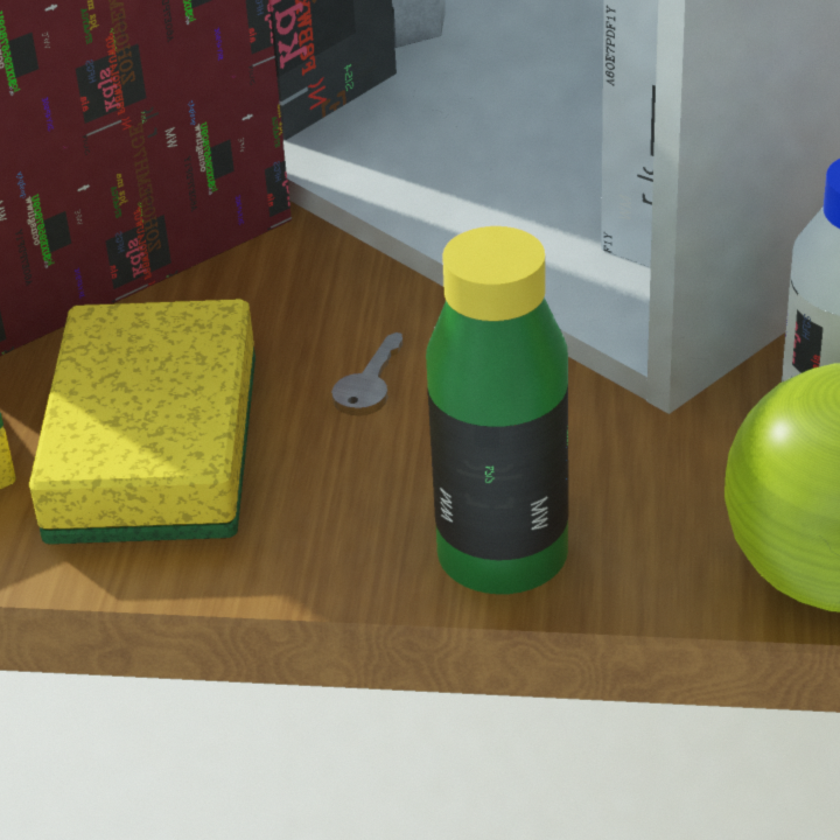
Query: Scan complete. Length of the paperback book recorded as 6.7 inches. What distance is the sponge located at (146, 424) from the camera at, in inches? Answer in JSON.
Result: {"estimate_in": 27}
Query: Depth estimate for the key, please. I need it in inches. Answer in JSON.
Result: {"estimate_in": 28.9}
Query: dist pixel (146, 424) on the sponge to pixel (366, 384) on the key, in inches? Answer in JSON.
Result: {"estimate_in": 3.5}
